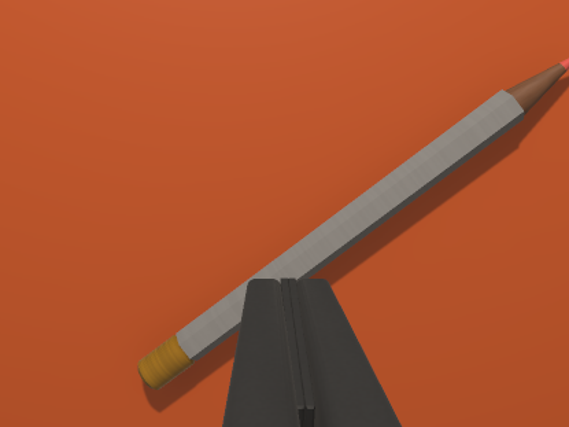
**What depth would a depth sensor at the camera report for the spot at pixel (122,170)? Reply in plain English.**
The depth of the spot at pixel (122,170) is 7 in.

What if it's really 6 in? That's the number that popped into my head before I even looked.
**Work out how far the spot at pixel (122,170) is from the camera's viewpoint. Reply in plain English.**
The camera sees the spot at pixel (122,170) at a depth of 7 in.

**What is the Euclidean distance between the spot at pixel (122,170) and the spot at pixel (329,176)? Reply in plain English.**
The Euclidean distance from the spot at pixel (122,170) to the spot at pixel (329,176) measures 2 in.

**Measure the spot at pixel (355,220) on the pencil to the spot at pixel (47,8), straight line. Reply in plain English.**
The direct distance between the spot at pixel (355,220) on the pencil and the spot at pixel (47,8) works out to 4 in.

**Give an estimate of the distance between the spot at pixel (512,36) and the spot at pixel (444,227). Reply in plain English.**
Measured in 3D, the distance from the spot at pixel (512,36) to the spot at pixel (444,227) is 2 in.

